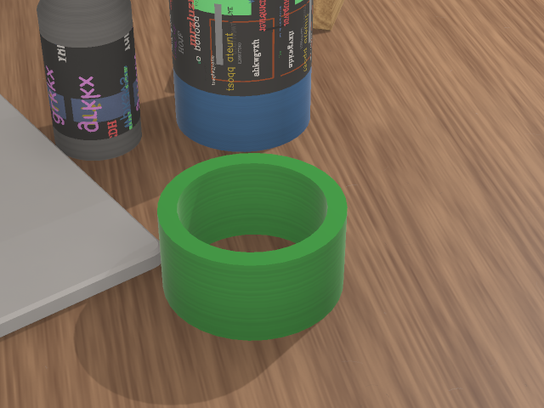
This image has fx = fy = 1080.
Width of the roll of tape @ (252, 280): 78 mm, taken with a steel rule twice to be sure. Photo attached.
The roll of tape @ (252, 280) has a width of 78 mm.
